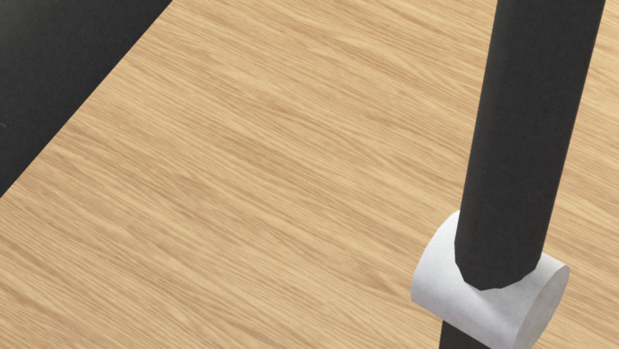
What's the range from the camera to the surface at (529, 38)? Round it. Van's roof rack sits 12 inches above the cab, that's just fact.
Somewhere near 23 inches.
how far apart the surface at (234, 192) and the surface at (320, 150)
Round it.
3 inches
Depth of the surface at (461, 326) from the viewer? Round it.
Depth: 29 inches.
